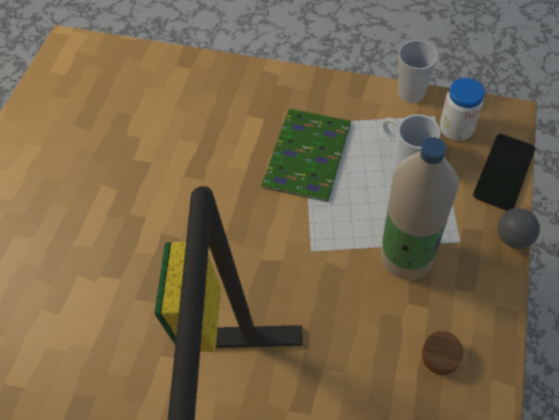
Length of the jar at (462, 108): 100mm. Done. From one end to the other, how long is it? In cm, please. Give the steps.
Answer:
Actual size = 10.0 cm (your figure)
So the length is 10.0 cm.
